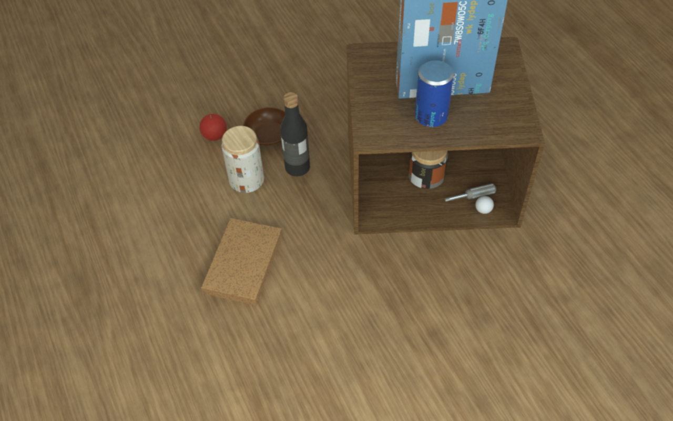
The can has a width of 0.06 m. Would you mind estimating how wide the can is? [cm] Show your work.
True size ≈ 6.0 cm (given)
So the width is 6.0 cm.
